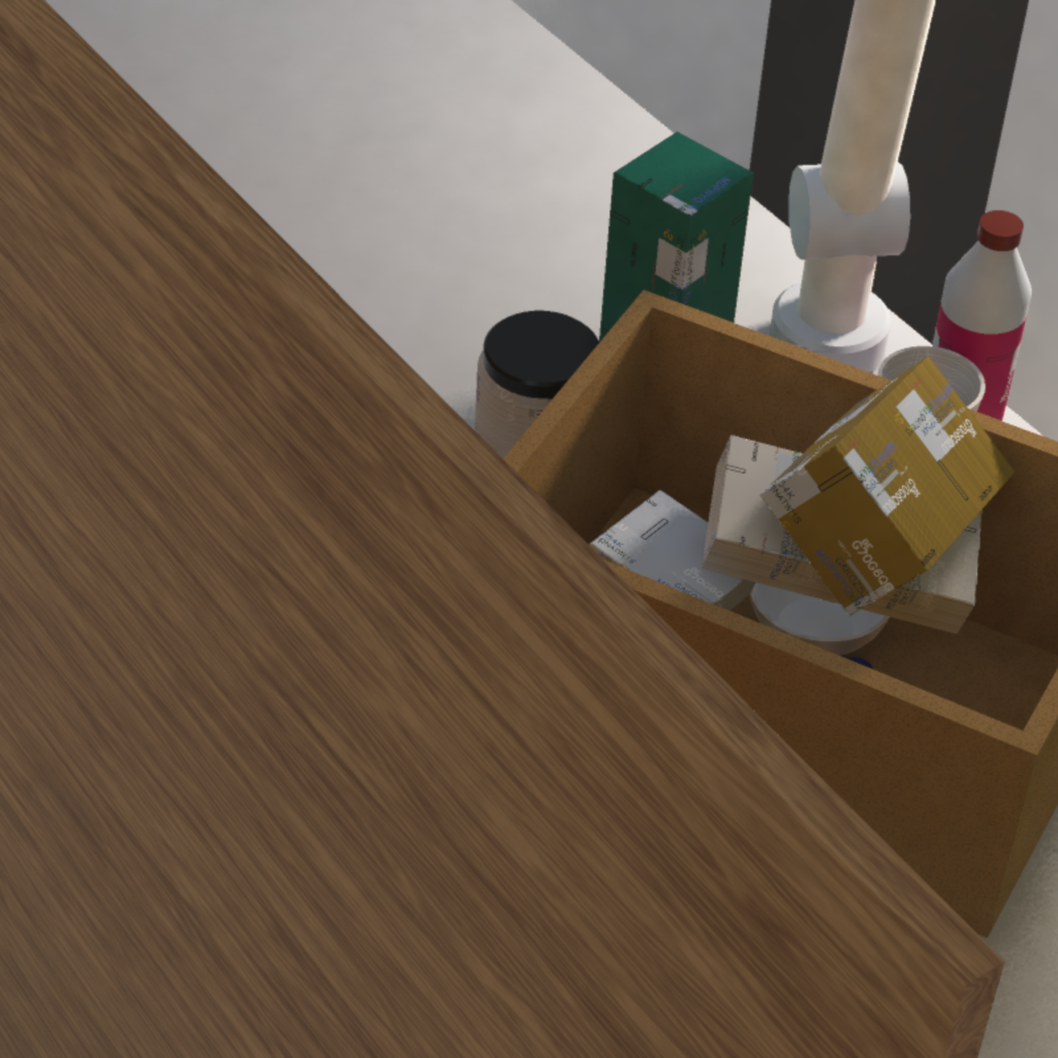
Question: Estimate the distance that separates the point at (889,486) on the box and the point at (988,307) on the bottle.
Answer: about 31 centimetres

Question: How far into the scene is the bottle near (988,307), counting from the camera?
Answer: about 186 centimetres

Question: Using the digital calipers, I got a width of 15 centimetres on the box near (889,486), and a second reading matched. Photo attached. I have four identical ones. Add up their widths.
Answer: 60 centimetres

